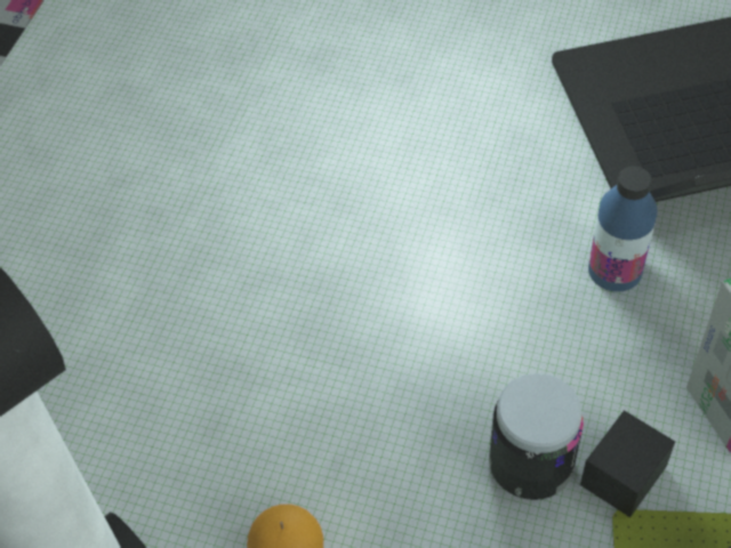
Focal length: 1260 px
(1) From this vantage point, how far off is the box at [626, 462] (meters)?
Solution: 1.087
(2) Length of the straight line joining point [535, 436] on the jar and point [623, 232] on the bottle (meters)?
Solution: 0.239
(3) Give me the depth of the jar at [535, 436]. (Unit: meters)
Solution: 1.048
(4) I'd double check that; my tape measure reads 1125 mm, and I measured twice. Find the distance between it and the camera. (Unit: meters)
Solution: 1.125
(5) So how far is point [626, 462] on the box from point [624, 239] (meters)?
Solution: 0.236
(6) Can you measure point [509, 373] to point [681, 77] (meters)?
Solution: 0.465
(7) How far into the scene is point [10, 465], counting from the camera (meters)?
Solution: 0.761
